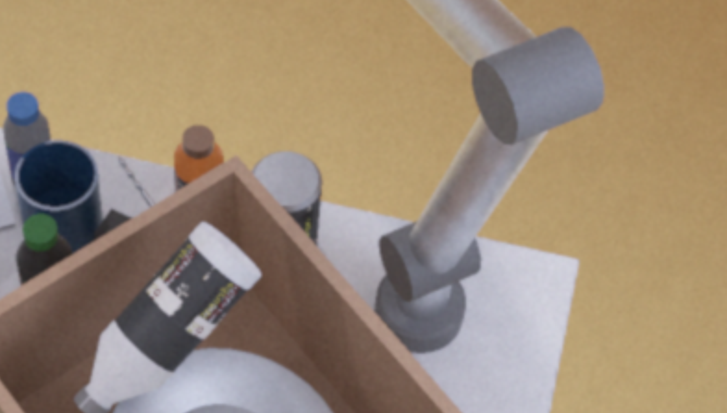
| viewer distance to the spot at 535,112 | 1.3 meters |
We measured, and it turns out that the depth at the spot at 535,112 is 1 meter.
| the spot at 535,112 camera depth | 1 meter |
